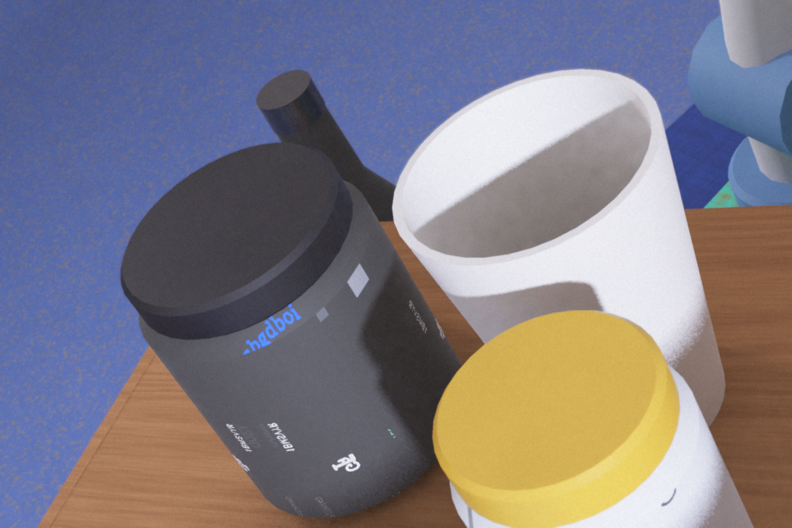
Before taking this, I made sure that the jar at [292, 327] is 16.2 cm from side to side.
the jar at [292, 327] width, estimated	16.2 cm
